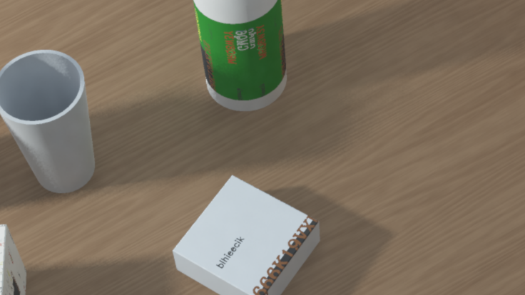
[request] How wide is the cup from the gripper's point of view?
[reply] about 2.4 in
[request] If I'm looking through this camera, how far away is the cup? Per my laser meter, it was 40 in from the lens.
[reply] 40 in
